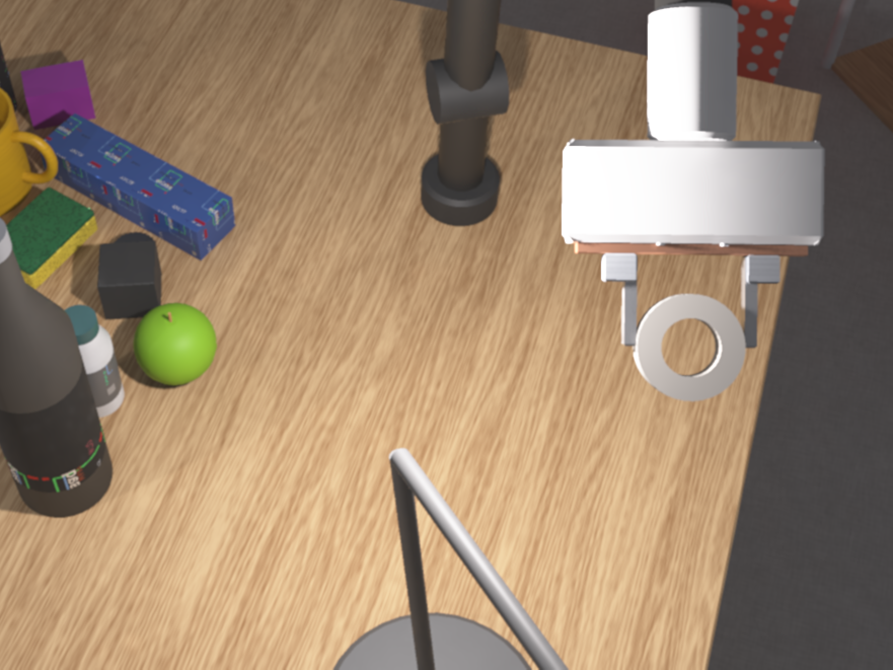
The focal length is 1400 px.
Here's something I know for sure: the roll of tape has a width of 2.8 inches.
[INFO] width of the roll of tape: 2.8 inches
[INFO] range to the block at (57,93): 64.5 inches
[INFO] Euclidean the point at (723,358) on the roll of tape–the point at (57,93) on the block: 38.2 inches
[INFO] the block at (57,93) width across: 2.9 inches
